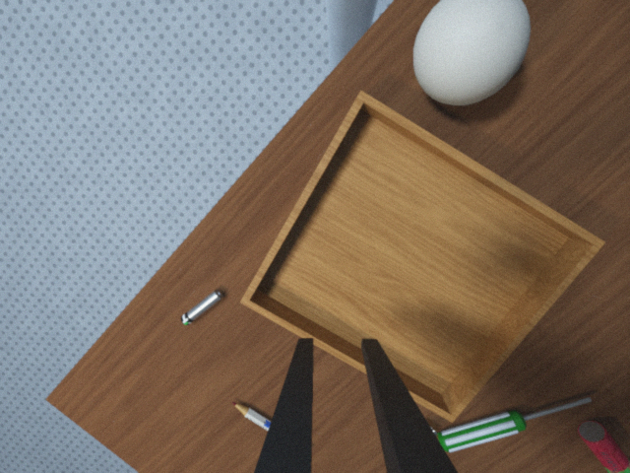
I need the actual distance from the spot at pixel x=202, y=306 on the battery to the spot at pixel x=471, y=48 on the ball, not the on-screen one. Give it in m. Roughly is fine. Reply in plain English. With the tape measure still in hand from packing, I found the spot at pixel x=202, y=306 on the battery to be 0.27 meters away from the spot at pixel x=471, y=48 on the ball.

Using the given value, 0.27 meters.

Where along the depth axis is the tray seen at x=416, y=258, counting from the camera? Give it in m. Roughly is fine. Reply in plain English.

It's 0.26 meters away.

